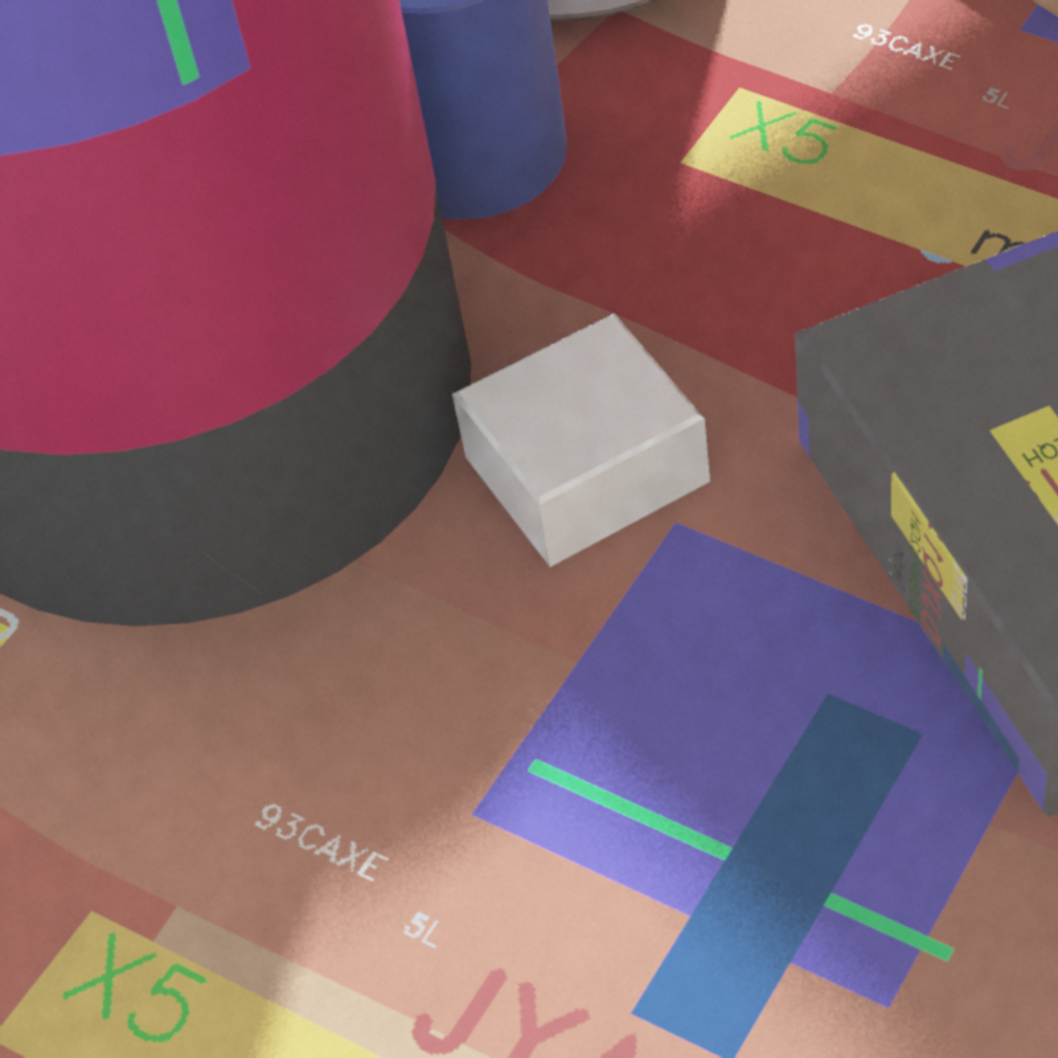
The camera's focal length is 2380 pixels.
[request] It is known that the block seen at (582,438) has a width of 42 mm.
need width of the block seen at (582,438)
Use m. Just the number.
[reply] 0.042
